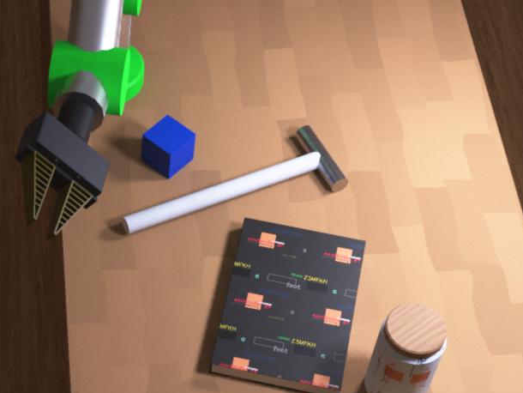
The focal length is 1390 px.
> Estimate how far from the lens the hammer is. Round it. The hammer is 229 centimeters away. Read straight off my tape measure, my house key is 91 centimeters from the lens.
229 centimeters.
